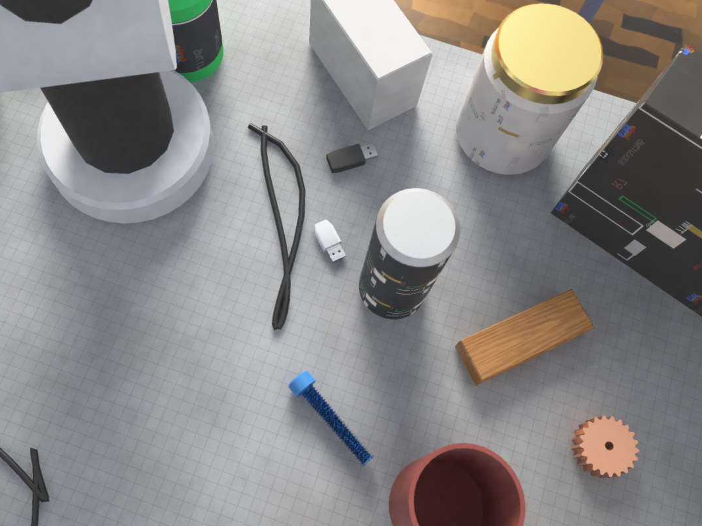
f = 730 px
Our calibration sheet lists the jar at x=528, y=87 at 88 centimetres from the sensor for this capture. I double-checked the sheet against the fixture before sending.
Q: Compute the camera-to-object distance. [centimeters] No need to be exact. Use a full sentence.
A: Measured from the camera, the jar at x=528, y=87 is 88 centimetres away.
